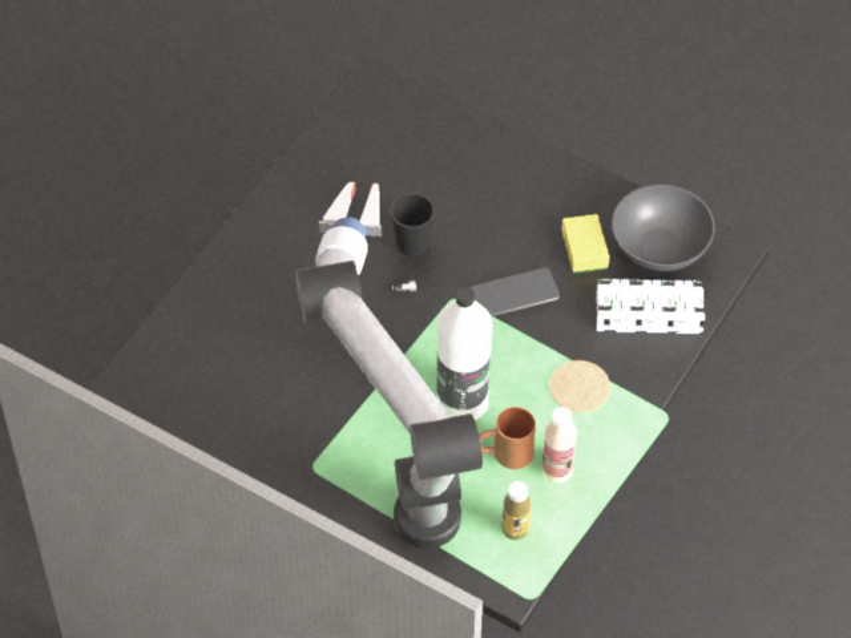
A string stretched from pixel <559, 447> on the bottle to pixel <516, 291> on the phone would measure 1.3 ft.
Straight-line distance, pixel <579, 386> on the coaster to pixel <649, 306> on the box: 0.6 ft.
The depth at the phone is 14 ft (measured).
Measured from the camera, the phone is 14 ft away.
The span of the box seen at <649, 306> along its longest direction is 0.6 ft.
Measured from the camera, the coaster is 13.6 ft away.
